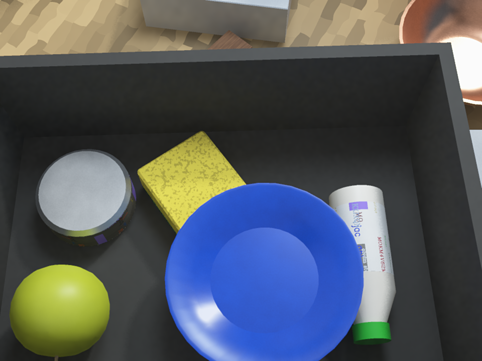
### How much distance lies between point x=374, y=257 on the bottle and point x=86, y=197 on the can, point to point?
~0.253 m

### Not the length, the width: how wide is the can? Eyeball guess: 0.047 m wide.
~0.083 m

